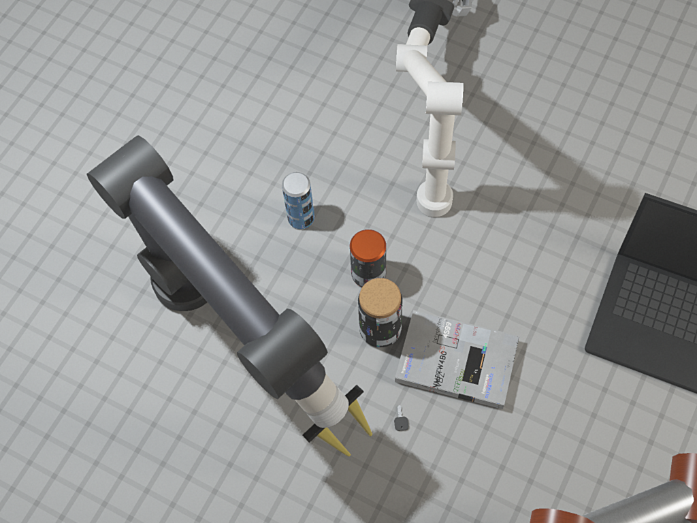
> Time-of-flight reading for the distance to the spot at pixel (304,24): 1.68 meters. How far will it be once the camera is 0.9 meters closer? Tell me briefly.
That comes to 0.78 meters.
